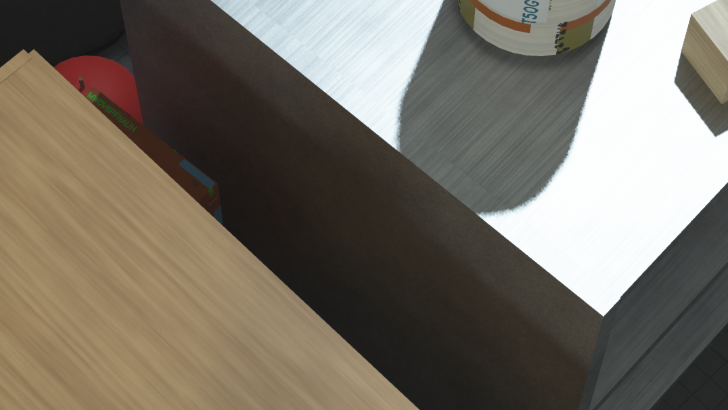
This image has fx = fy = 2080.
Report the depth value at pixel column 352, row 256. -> 40.9 inches
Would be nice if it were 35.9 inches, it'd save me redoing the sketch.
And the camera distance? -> 40.9 inches
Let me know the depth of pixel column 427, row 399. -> 44 inches
